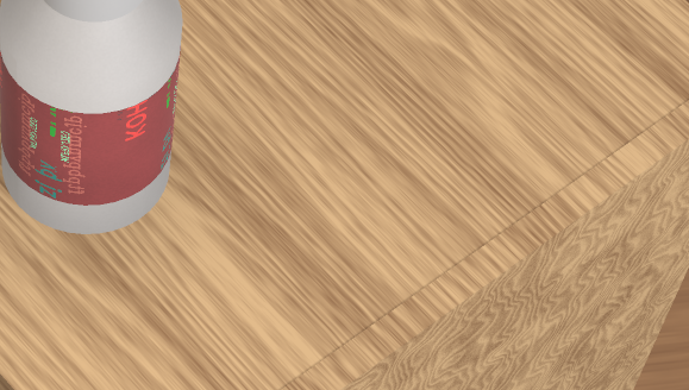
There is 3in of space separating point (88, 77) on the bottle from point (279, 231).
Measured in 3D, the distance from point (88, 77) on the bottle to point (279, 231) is 3in.
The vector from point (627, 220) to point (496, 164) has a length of 1.8in.
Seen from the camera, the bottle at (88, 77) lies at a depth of 19.4in.
